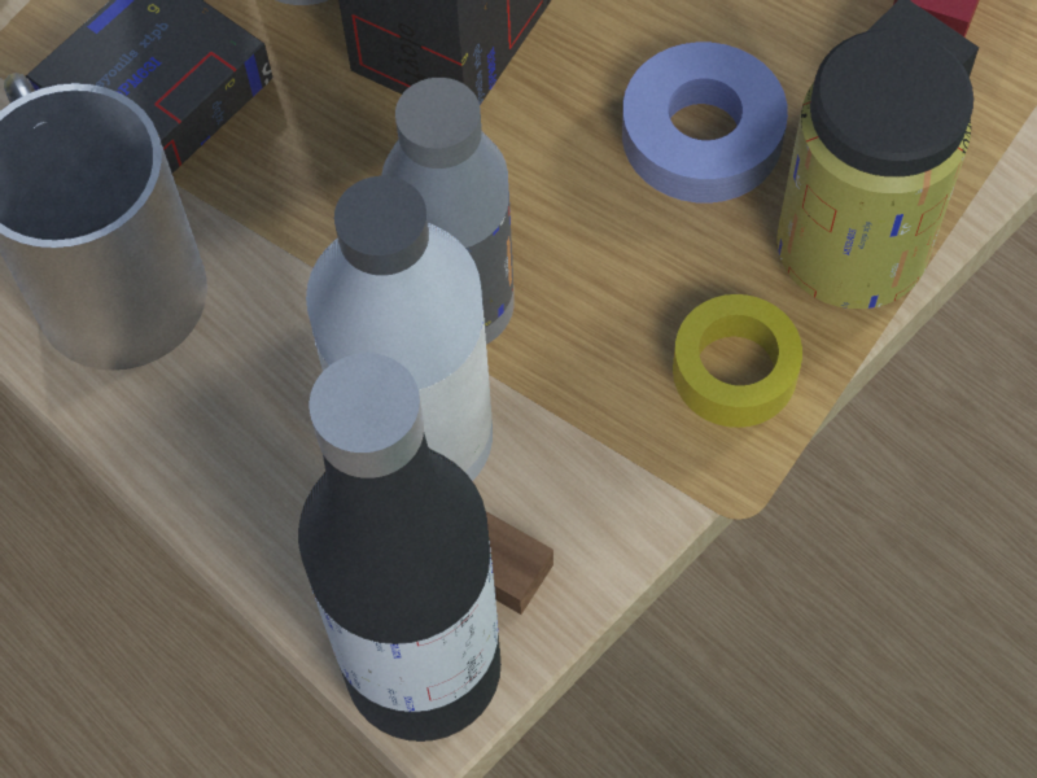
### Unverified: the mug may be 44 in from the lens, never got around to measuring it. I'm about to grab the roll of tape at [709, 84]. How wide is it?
2.7 in

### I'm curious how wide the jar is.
2.4 in

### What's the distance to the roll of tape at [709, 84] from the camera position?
31.9 in

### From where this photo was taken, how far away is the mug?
30.4 in

